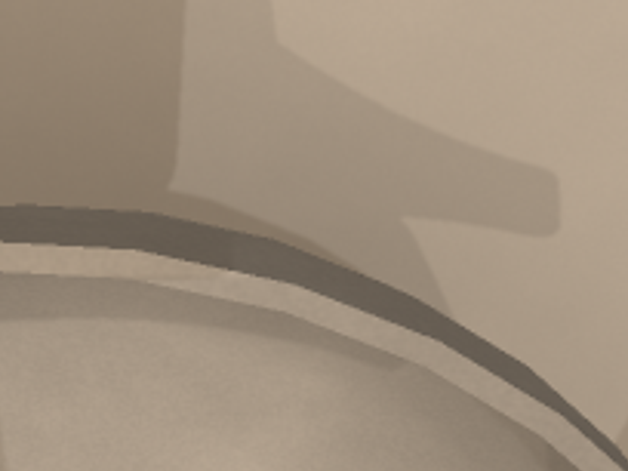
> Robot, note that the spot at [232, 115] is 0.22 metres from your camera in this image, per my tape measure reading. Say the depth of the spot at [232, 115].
According to the information above, 0.22 metres.
